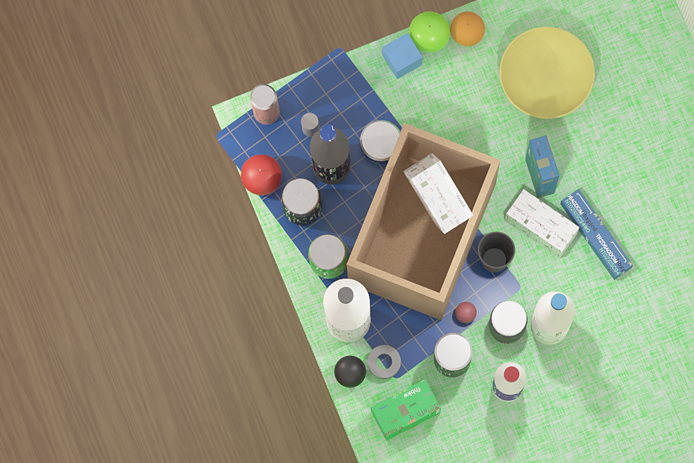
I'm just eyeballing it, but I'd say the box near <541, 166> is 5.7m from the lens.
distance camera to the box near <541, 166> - 4.96m
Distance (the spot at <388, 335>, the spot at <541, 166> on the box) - 0.46m
